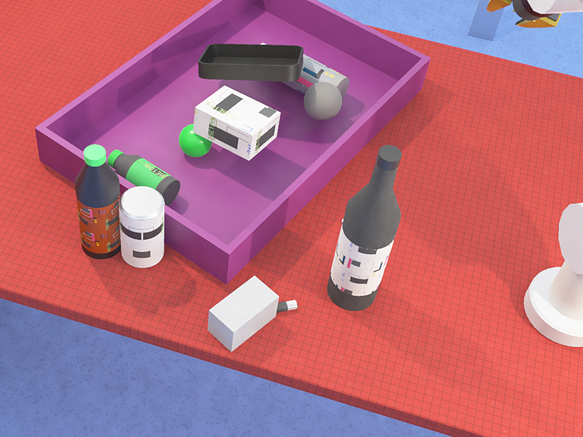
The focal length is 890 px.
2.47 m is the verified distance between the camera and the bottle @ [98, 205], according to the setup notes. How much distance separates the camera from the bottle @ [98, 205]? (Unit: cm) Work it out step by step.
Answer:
Depth ≈ 247.0 cm (from the question)
Answer: 247.0 cm
